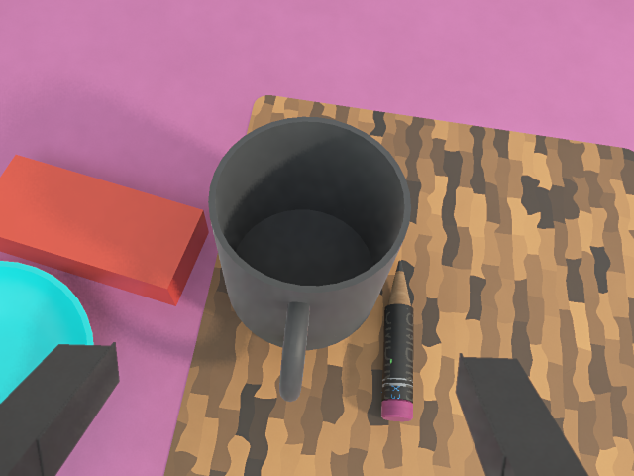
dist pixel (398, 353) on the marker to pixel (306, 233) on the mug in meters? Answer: 0.09
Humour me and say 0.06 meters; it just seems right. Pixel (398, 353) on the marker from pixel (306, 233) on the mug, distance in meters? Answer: 0.09
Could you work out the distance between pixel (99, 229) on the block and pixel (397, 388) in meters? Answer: 0.18
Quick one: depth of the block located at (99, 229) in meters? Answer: 0.31
